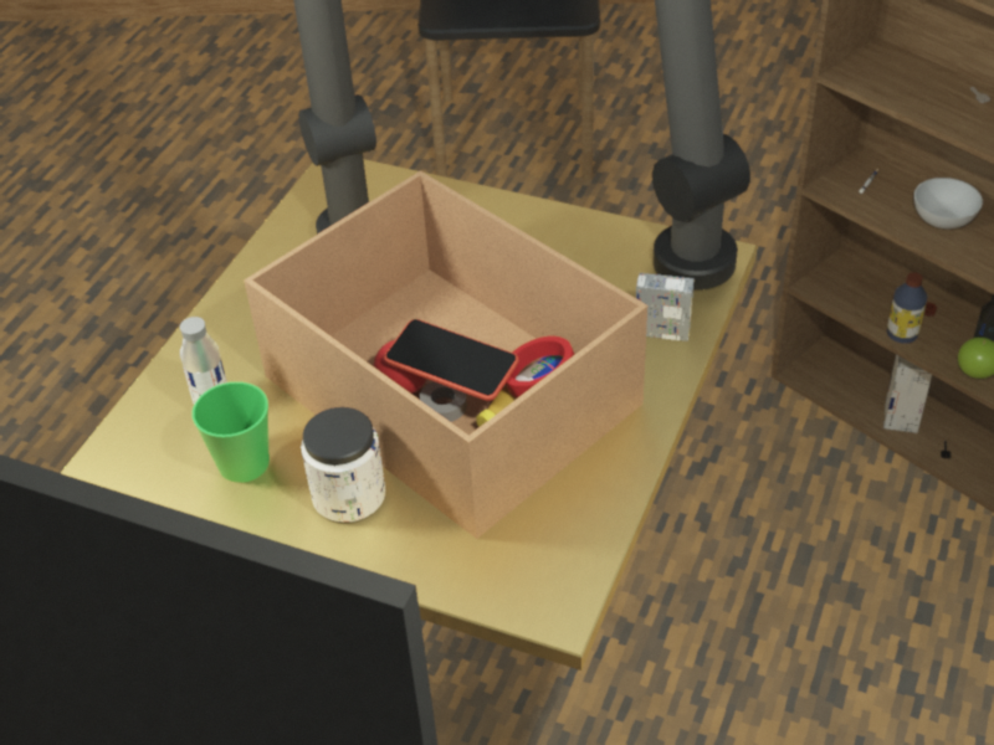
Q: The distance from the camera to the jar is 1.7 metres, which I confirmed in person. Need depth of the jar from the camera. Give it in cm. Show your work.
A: Distance ≈ 170.0 cm, as given
So the depth is 170.0 cm.
